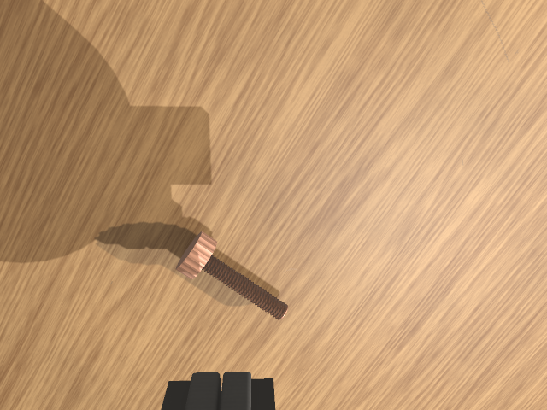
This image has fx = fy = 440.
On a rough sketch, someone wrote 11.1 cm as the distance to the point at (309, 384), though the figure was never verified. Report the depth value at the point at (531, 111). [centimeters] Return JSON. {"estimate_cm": 18}
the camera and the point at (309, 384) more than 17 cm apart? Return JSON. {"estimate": true}
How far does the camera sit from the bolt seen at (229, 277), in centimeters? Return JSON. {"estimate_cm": 18.5}
